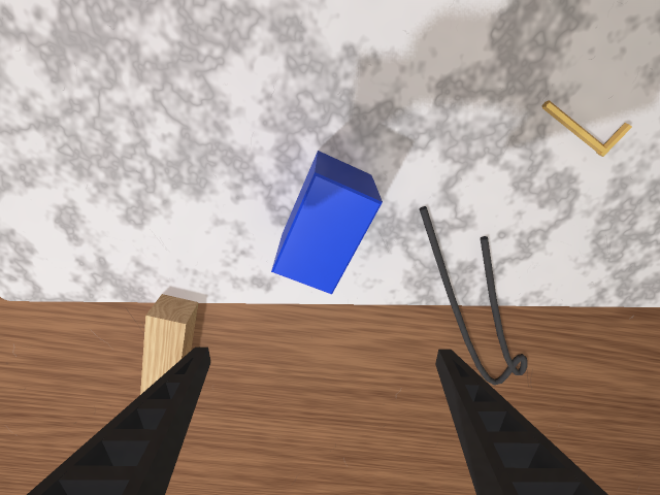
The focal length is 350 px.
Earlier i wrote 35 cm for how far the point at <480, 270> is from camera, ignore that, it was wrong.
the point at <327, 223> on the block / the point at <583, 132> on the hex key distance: 17.9 cm
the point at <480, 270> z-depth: 28 cm
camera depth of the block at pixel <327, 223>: 19.7 cm
